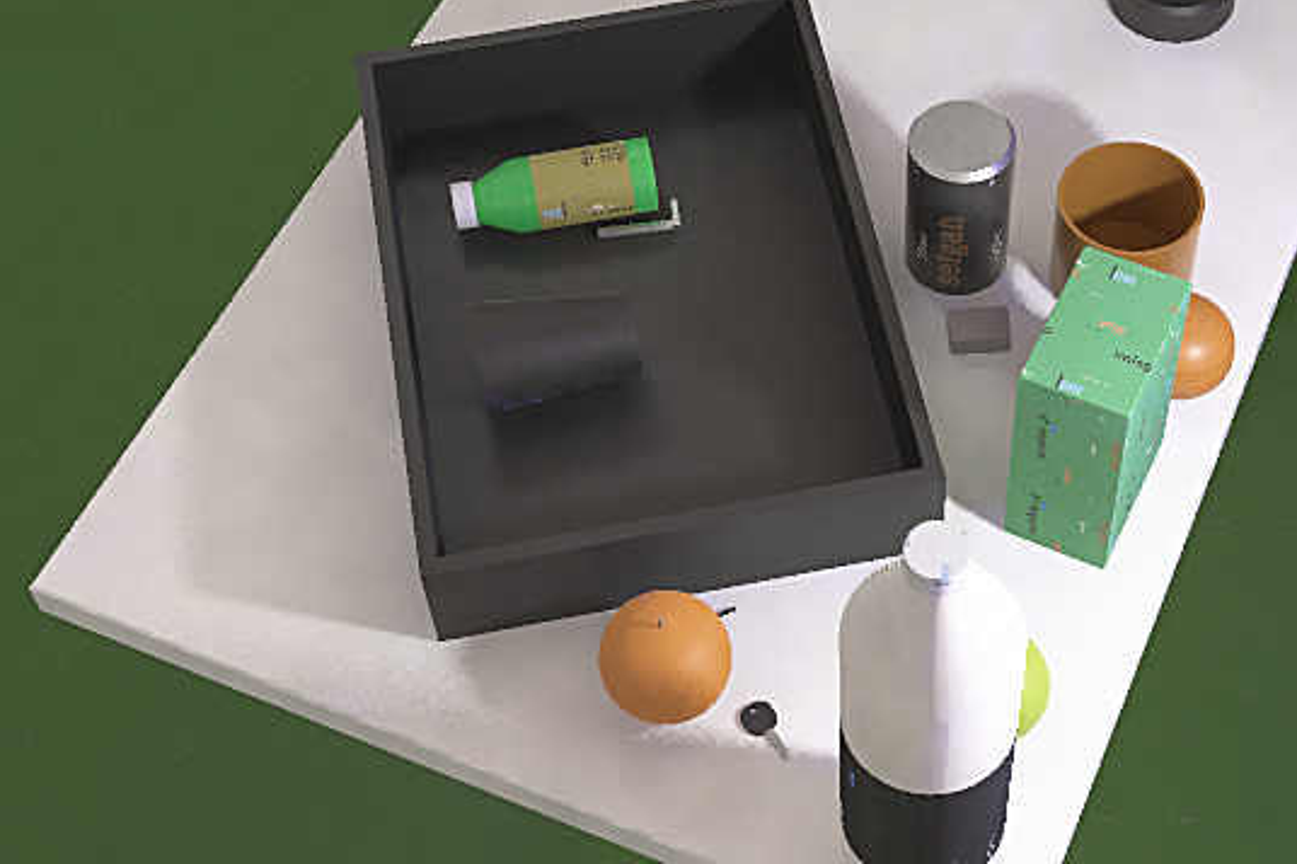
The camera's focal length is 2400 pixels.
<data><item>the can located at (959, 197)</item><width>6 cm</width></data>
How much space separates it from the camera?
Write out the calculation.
Actual span = 6.0 cm (given)
Edge pixels: (905, 194), (1009, 199)
Span in pixels = √((1009 − 905)² + (199 − 194)²) = 104 px
Depth = focal length × actual span ÷ span in pixels = 2400 × 6.0 ÷ 104 = 138.5 cm
